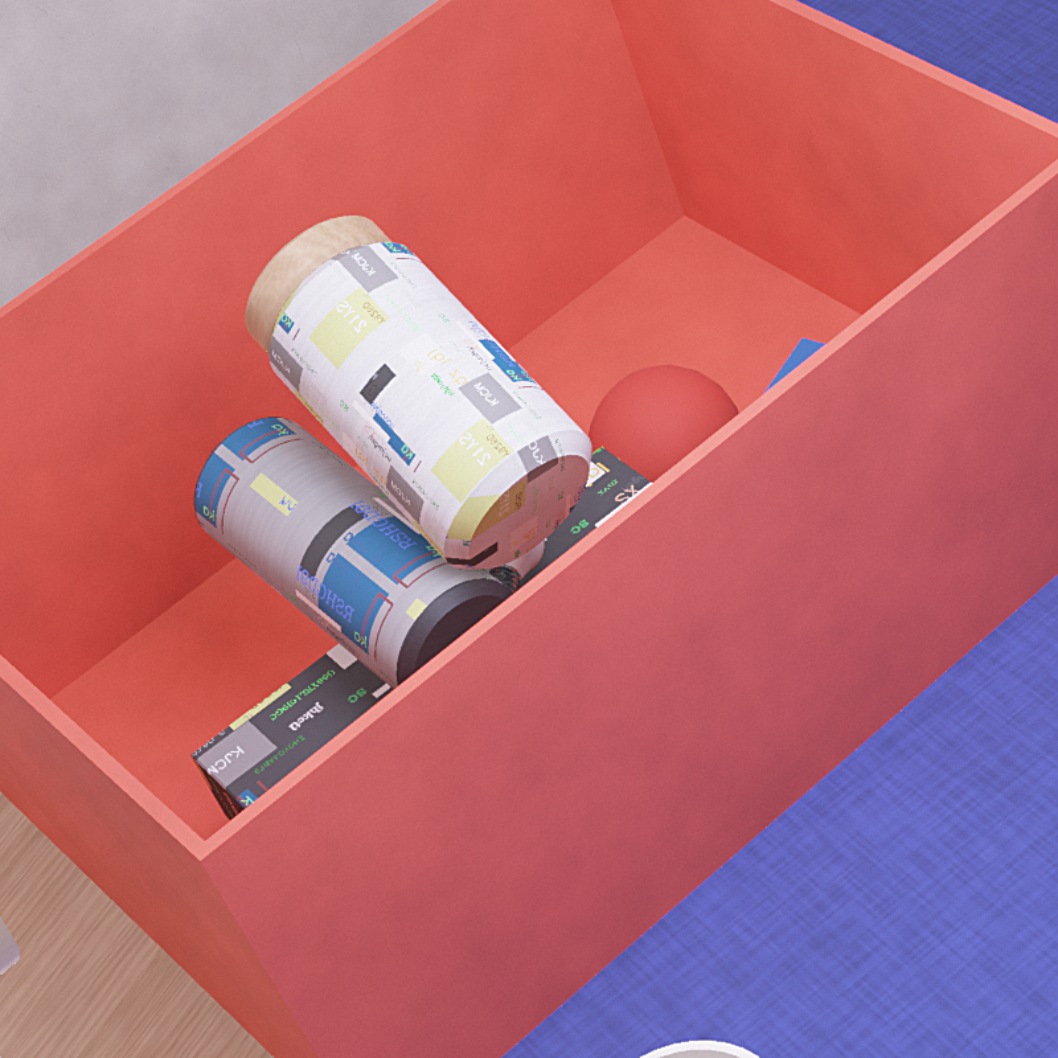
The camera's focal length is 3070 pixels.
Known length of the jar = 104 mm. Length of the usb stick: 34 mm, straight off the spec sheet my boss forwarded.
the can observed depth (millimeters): 828
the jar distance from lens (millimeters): 798
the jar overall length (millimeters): 104
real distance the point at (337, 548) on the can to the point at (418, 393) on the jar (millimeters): 56
